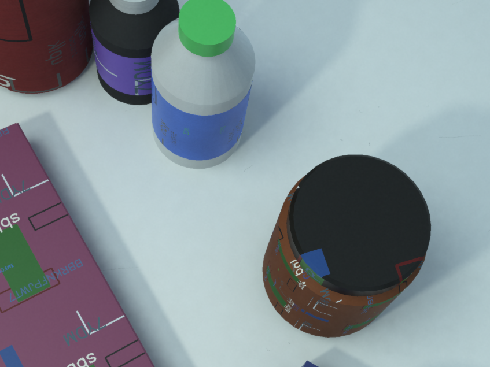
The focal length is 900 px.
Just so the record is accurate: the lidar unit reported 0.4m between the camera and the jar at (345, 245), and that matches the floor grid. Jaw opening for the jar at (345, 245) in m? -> about 0.068m
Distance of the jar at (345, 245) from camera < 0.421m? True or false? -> true
